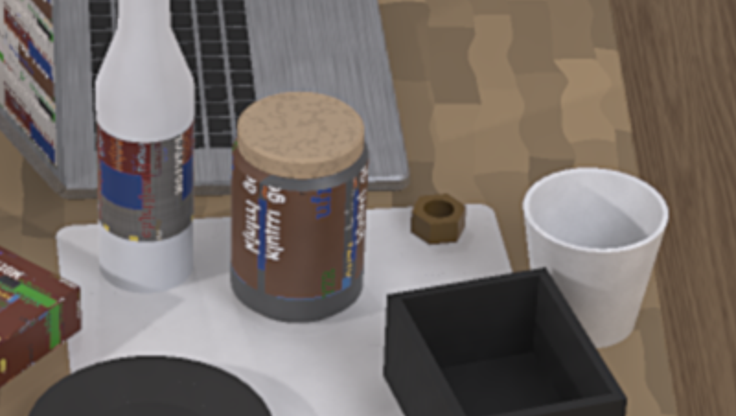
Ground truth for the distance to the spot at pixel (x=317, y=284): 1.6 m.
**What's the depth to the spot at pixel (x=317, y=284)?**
It's 1.6 m, as stated.

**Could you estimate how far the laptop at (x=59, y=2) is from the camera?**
1.85 m from the camera.

